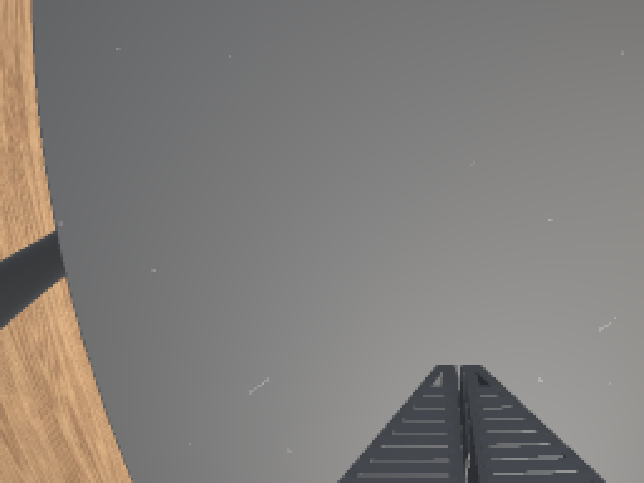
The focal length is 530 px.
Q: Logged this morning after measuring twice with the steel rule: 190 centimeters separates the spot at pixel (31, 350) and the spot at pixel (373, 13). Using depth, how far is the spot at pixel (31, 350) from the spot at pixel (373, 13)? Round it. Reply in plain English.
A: It's 190 centimeters.
